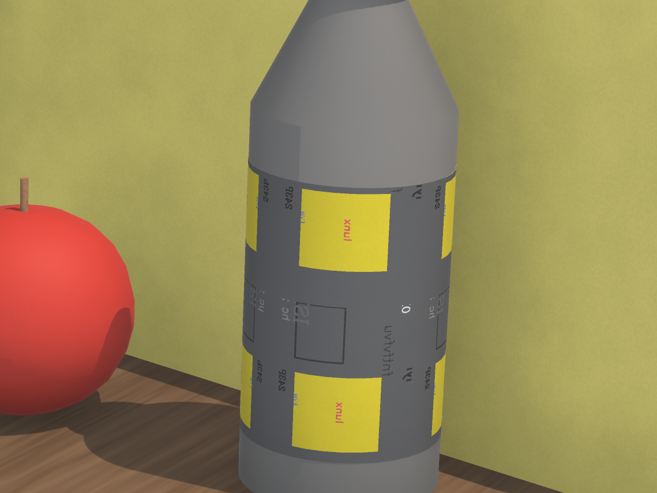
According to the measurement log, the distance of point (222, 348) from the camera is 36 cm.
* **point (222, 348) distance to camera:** 36 cm
